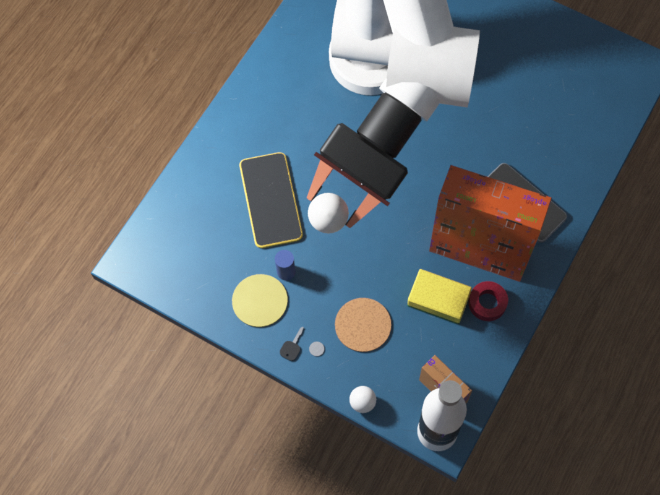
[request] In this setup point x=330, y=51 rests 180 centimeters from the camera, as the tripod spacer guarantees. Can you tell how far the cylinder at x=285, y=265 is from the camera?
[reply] 163 centimeters.
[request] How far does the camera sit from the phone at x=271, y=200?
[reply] 173 centimeters.
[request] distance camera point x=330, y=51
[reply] 180 centimeters.
